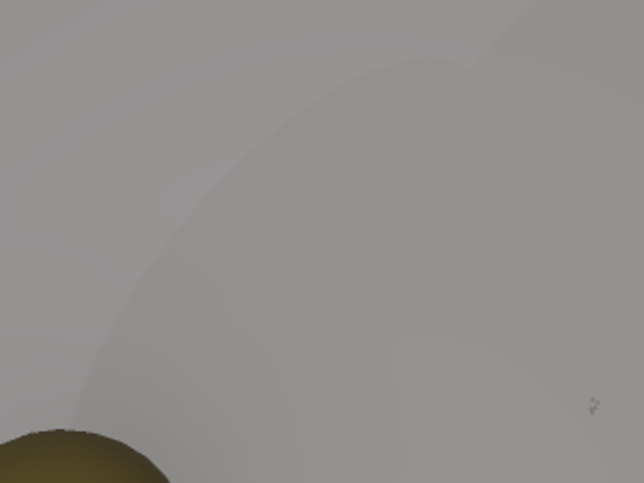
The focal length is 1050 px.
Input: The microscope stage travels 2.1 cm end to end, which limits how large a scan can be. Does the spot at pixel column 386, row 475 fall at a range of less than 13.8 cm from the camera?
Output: No.
